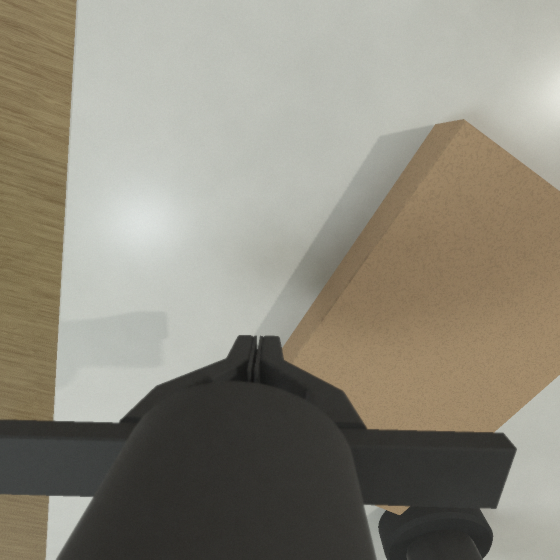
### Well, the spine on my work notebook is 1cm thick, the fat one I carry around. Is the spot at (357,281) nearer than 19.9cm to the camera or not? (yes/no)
yes

